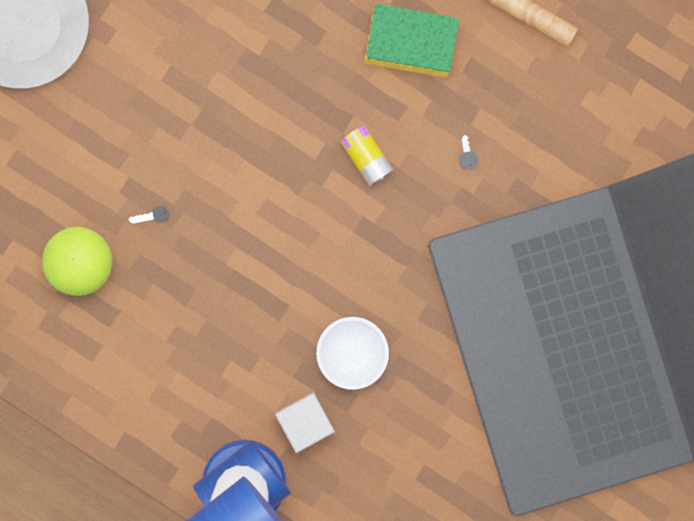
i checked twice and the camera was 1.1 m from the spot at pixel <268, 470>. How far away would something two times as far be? 2.2 m.
